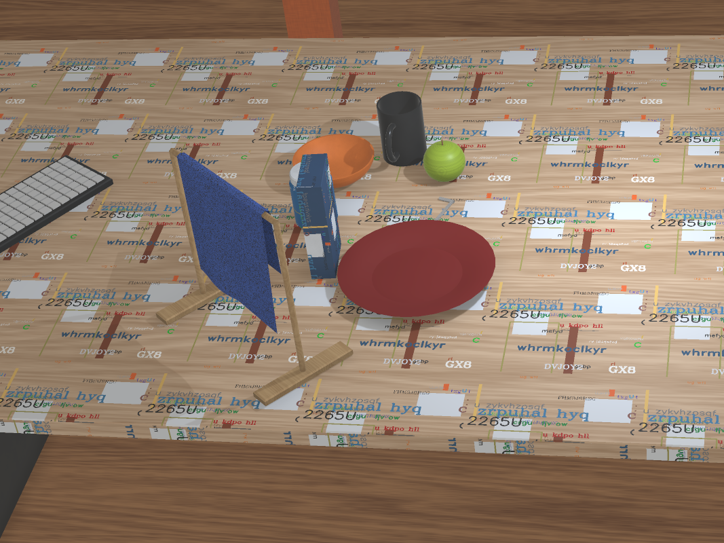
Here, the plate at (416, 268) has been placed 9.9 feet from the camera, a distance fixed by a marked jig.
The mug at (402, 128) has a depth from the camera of 10.6 feet.
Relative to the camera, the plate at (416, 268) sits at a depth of 9.9 feet.
